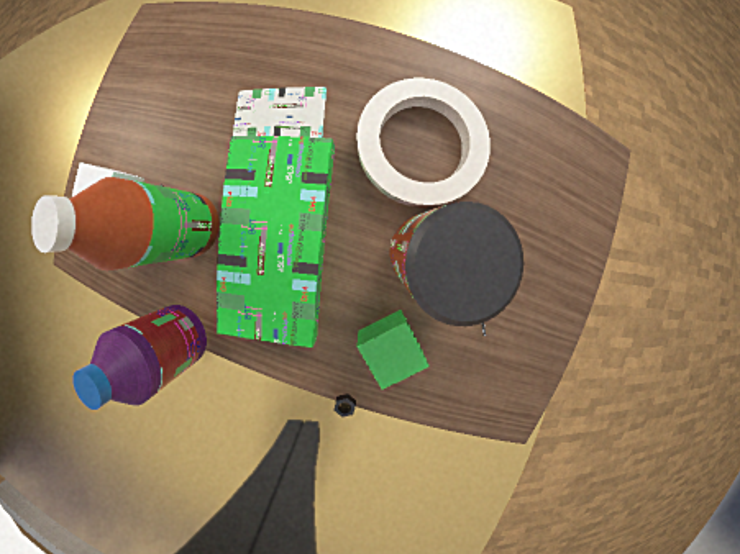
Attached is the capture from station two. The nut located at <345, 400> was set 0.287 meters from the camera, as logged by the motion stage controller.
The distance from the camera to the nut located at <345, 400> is 0.287 meters.
